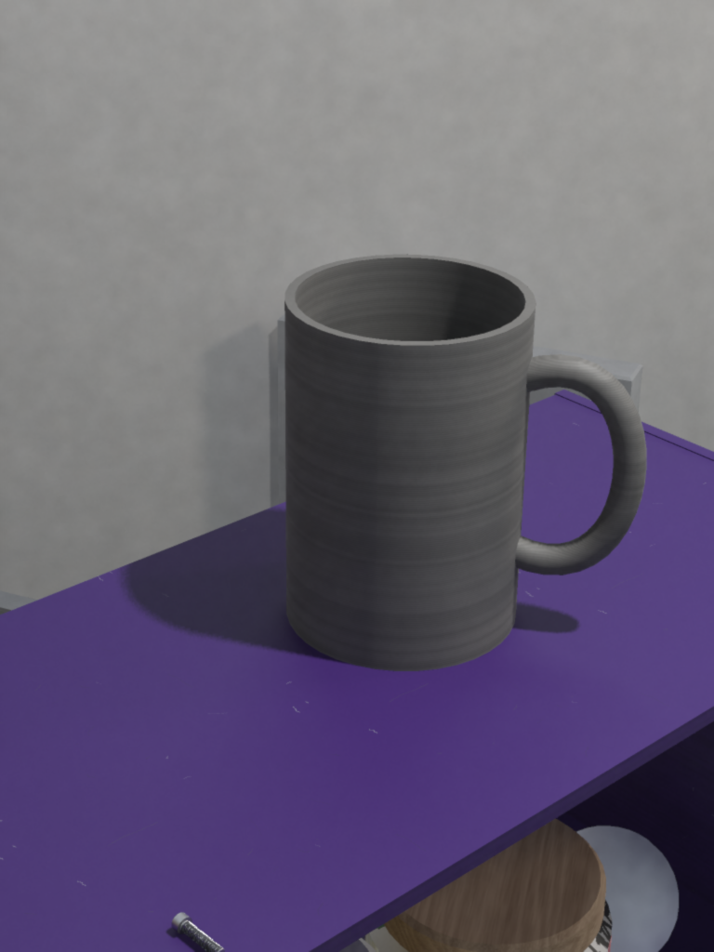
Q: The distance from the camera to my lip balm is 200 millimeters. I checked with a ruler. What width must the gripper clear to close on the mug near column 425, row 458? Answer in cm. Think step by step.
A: Depth ≈ 52.1 cm
Opposite edges: (285, 463), (646, 461)
Apparent span = √((646 - 285)² + (463 - 461)²) = 361 px
Focal length ≈ 1730 px
Physical span = depth · apparent span / focal length = 52.1 · 361 / 1730 = 10.9 cm
